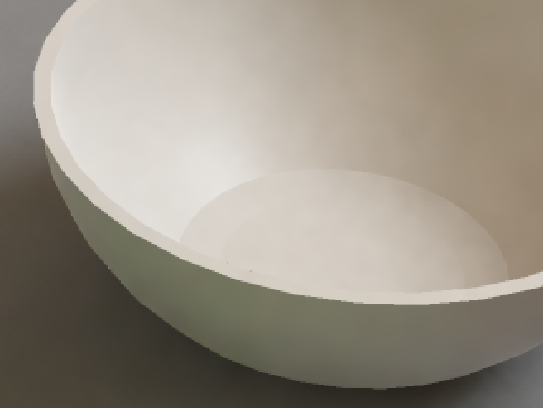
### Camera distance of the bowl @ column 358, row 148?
Approx. 544 mm

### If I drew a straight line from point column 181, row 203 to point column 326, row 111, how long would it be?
Approx. 37 mm

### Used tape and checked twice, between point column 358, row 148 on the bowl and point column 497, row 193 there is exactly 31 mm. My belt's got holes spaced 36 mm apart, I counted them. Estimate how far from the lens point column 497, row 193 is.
Approx. 579 mm

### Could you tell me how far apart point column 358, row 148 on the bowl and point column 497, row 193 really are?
31 mm

